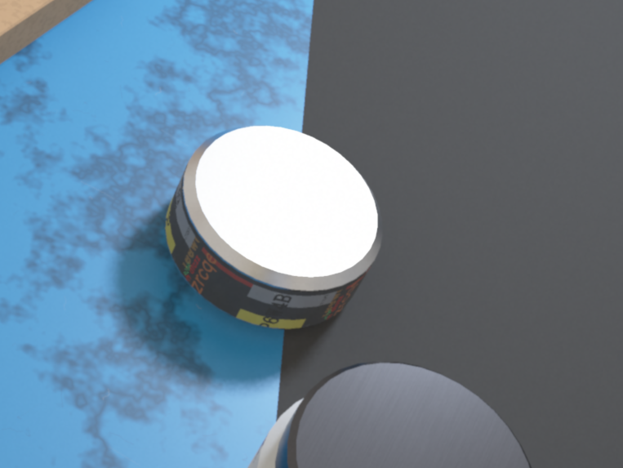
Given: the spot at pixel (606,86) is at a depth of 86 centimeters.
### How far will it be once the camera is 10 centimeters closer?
76 centimeters

